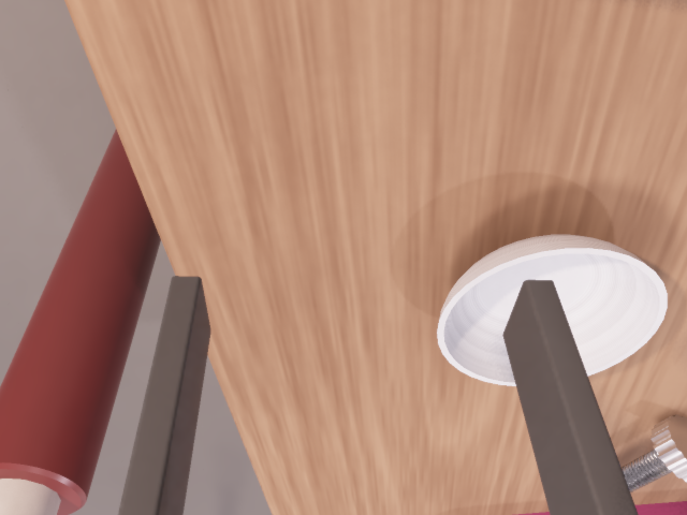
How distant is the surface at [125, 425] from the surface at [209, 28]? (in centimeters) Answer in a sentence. The distance is about 187.4 centimetres.
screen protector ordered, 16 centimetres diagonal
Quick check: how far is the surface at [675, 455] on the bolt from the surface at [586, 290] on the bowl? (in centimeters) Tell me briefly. 14.5 centimetres
